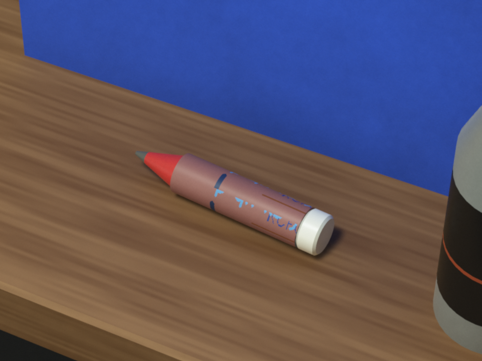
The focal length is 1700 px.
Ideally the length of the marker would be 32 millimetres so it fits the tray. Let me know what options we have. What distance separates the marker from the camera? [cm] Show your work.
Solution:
Actual size ≈ 8.6 cm
Edge pixels: (135, 152), (329, 238)
Size in pixels = √((329 − 135)² + (238 − 152)²) = 212 px
Depth = focal length × actual size / size in pixels = 1700 × 8.6 / 212 = 69.0 cm
